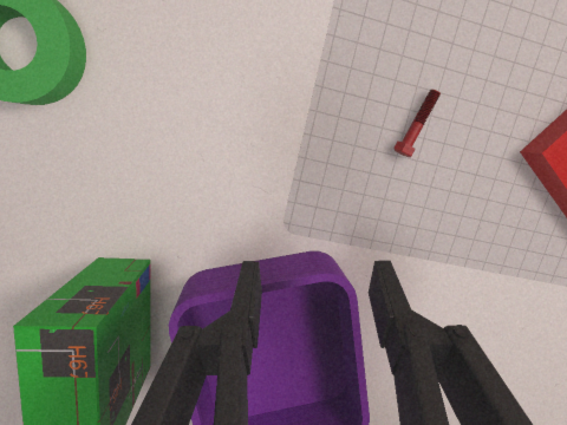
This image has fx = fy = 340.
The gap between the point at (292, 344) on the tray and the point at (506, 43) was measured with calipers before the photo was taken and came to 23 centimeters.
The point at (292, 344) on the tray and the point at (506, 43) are 23 centimeters apart.
